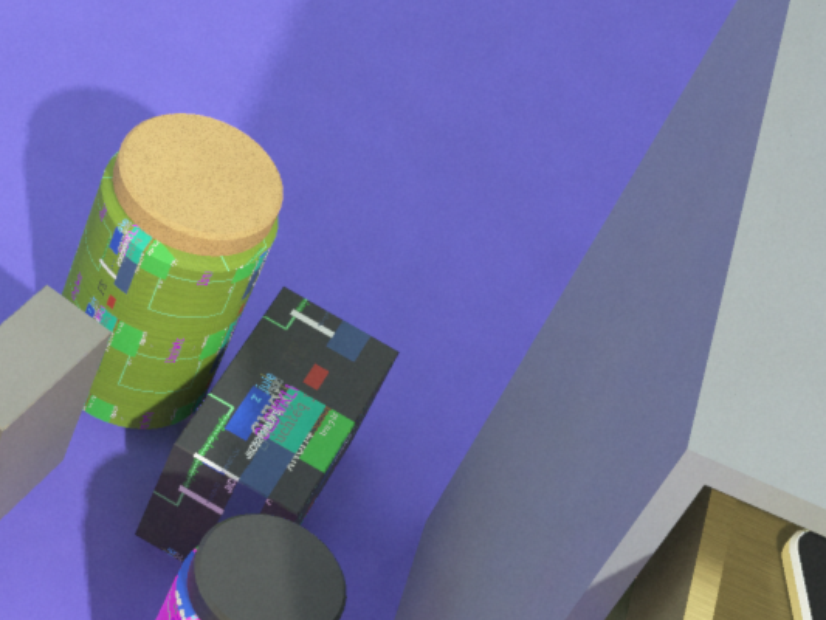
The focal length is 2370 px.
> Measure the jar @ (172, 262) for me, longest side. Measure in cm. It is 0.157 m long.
15.7
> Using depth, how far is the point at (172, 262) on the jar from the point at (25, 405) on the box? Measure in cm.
9.9
